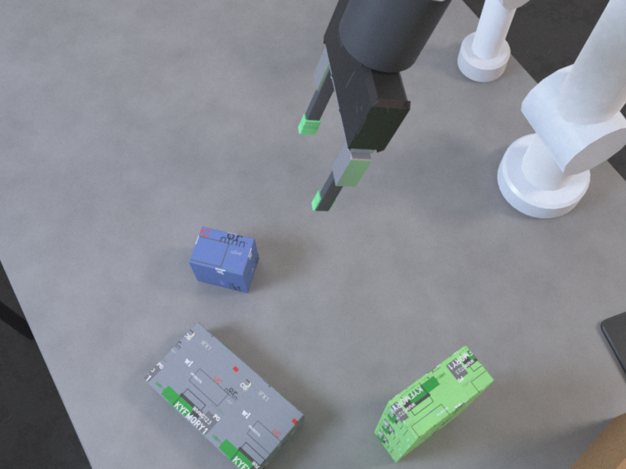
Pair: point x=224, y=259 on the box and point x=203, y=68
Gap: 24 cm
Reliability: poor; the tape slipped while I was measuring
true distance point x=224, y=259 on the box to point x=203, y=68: 33.2 cm
